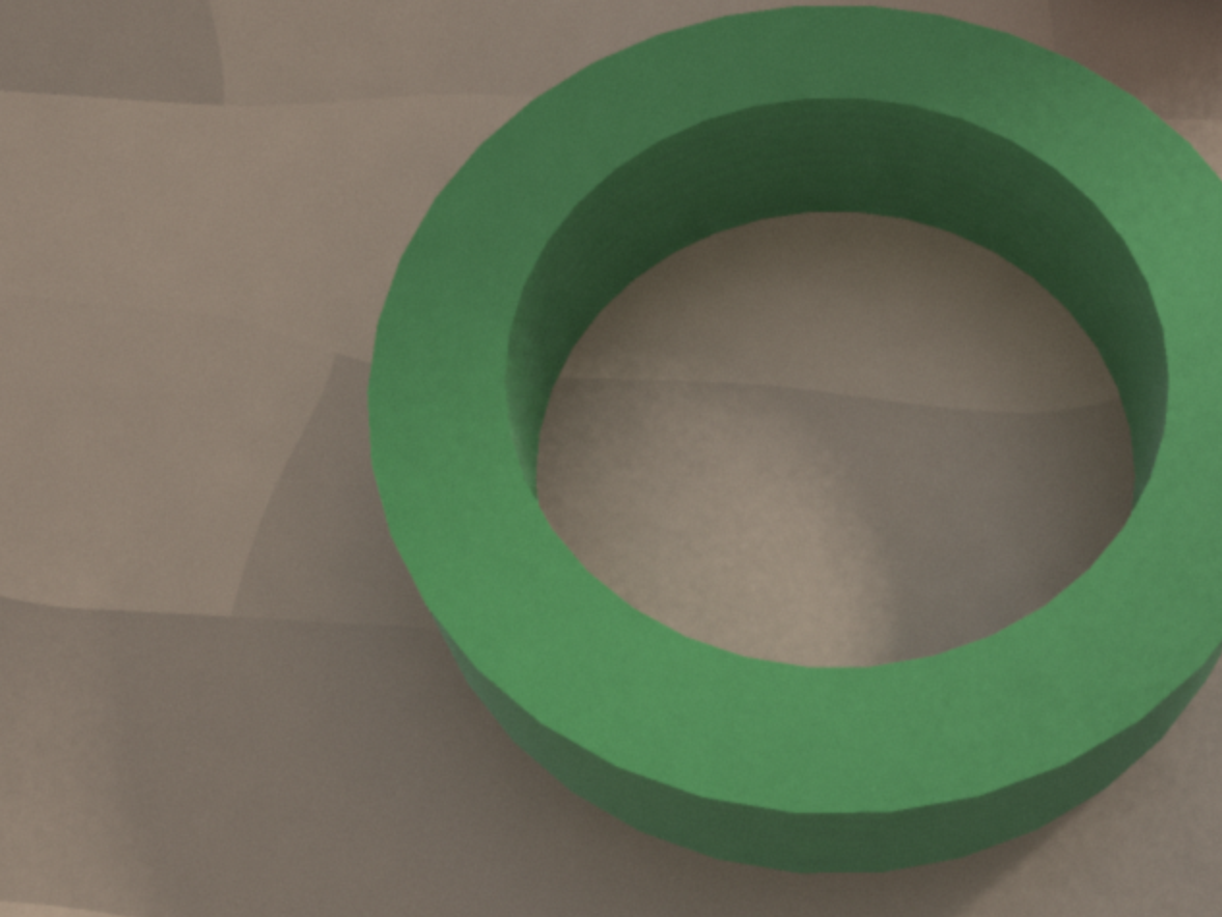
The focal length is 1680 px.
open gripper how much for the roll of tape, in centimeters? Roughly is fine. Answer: 11
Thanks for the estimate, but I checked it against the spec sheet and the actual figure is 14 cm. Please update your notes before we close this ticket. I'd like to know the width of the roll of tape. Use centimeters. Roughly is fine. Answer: 14
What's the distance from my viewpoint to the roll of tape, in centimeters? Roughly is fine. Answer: 29
